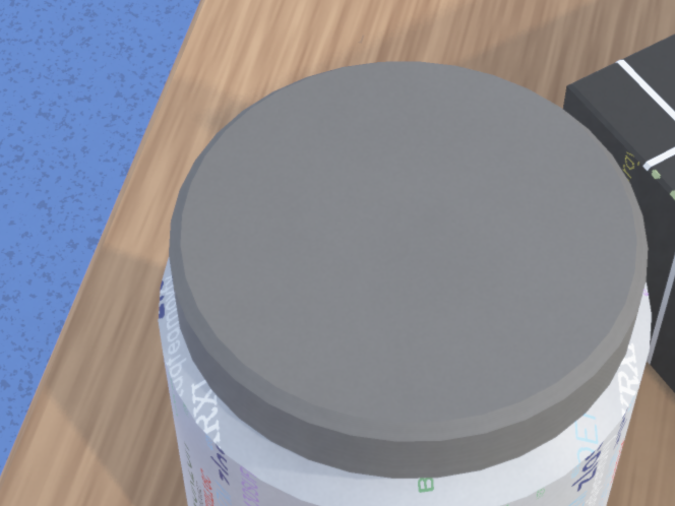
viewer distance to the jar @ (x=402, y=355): 239 millimeters
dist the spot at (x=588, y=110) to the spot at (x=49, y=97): 1196 millimeters
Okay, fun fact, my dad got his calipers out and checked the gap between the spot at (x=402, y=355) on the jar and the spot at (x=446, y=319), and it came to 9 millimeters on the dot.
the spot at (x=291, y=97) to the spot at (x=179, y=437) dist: 59 millimeters
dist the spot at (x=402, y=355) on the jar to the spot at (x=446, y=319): 9 millimeters
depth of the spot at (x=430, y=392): 224 millimeters
